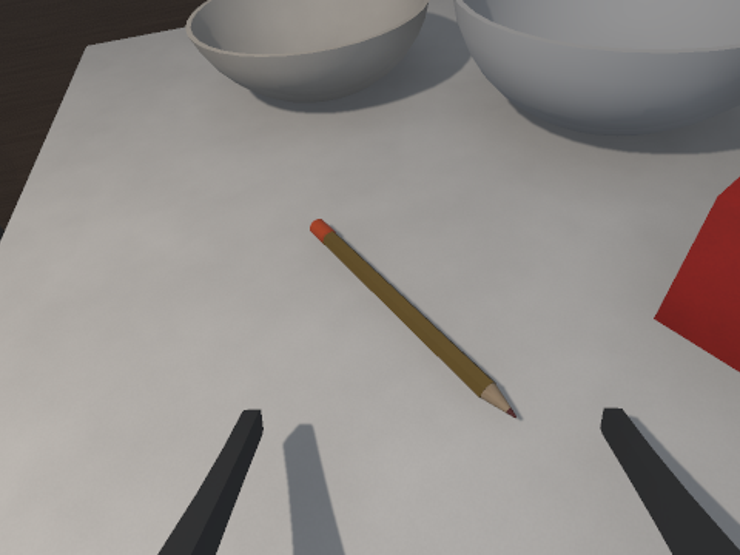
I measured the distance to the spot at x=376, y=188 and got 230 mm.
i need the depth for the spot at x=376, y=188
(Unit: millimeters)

230

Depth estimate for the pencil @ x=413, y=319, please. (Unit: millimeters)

165

